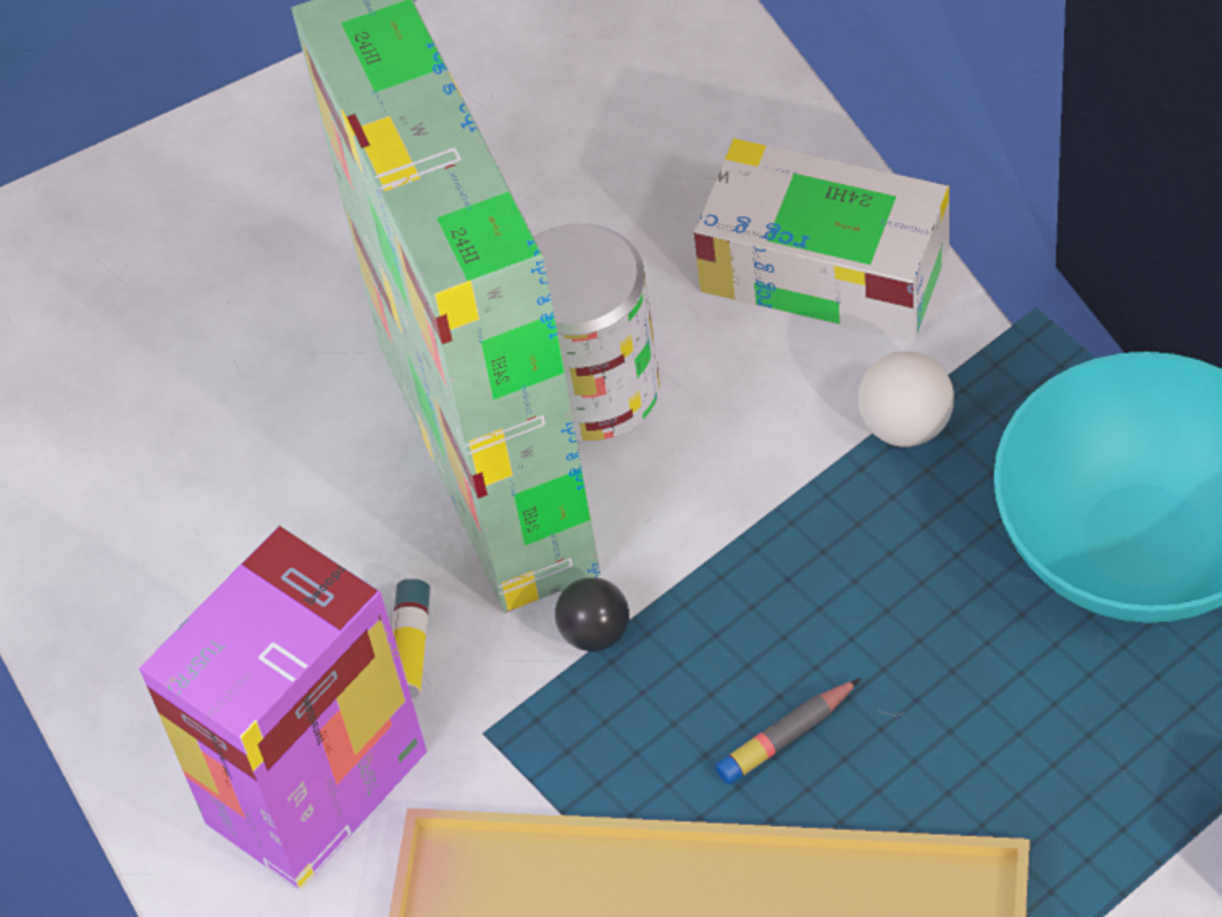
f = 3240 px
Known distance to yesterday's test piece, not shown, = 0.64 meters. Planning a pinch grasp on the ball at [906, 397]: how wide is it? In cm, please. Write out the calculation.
Distance from the camera ≈ 176.5 cm
Opposite edges: (872, 365), (939, 431)
Apparent size = √((939 - 872)² + (431 - 365)²) = 94 px
Actual size = distance from the camera · apparent size / focal length = 176.5 · 94 / 3240 = 5.1 cm
